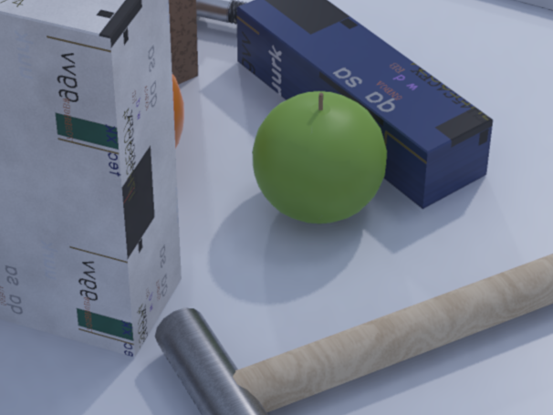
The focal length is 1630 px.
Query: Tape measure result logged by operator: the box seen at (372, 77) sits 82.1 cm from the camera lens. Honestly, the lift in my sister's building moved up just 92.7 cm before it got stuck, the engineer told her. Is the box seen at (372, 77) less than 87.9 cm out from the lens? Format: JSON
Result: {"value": true}
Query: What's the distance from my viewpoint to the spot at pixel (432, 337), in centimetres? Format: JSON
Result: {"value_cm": 71.6}
